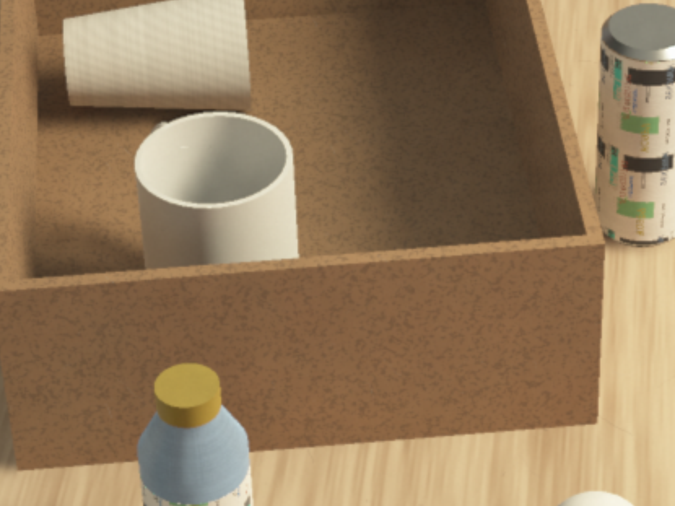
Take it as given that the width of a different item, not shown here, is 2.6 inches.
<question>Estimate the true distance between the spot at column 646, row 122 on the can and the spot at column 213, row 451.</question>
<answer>13.4 inches.</answer>
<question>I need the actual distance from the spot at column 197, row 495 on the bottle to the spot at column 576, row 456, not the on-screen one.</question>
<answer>8.9 inches.</answer>
